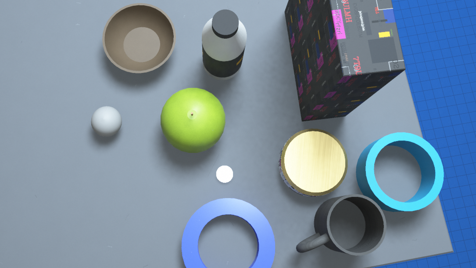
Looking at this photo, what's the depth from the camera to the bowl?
Roughly 78.9 centimetres
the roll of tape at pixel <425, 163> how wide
Roughly 10.6 centimetres
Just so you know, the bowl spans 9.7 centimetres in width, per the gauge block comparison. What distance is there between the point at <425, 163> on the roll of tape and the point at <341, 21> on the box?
Roughly 29.2 centimetres
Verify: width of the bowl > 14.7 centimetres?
No
